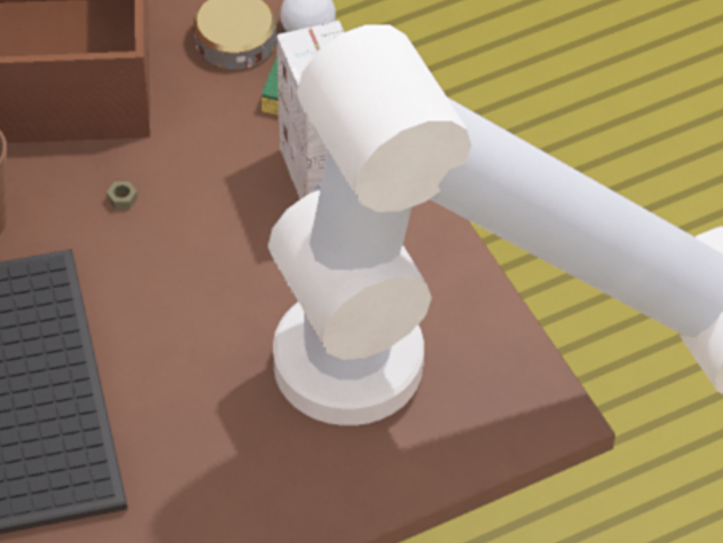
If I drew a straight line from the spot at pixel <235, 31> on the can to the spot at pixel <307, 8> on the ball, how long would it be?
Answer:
They're about 0.08 m apart.
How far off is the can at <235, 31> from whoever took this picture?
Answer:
I'd estimate 2.64 m.
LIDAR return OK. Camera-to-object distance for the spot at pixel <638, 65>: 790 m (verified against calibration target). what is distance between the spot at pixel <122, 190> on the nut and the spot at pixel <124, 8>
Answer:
Just about 0.25 m.
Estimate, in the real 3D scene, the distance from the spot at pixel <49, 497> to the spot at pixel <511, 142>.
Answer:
Approximately 0.53 m.
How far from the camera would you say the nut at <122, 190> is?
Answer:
Maybe 2.55 m.
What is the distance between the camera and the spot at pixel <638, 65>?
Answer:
About 3.71 m, going by the photo. Is 790 m a typo?
